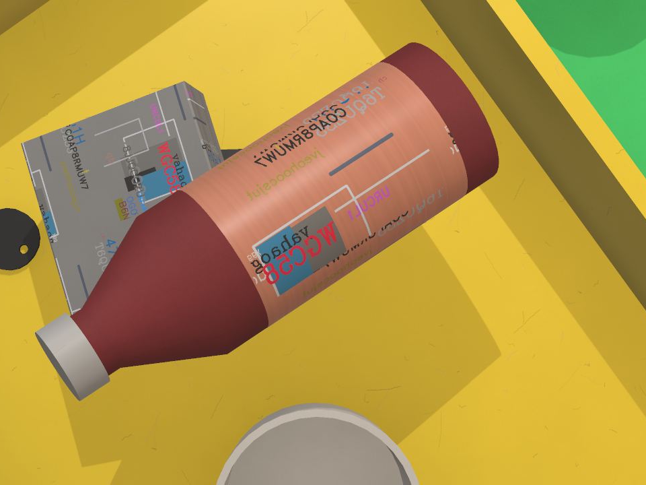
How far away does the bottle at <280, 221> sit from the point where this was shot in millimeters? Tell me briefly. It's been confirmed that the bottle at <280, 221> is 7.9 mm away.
That 7.9 mm doesn't fit this picture. I'd estimate 632 mm.

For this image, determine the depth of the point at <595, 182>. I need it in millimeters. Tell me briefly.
Estimated at 702 mm.

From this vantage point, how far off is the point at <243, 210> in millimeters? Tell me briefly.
That's 632 mm.

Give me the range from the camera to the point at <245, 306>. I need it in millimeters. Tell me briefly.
The depth is 633 mm.

